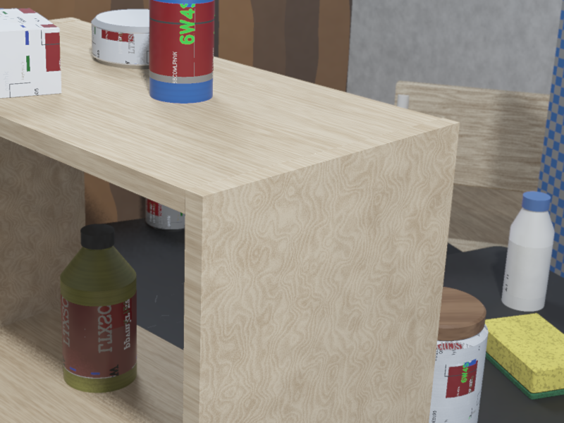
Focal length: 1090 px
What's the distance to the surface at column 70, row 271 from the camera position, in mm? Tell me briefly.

The surface at column 70, row 271 sits about 970 millimetres away.

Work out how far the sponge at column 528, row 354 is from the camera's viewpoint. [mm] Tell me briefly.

It's roughly 1058 millimetres from the lens.

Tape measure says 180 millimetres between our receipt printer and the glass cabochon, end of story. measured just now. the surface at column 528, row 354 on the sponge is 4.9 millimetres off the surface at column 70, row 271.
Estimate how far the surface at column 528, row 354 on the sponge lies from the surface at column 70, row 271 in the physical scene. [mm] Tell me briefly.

About 446 millimetres, going by the photo. Is 4.9 millimetres a typo?

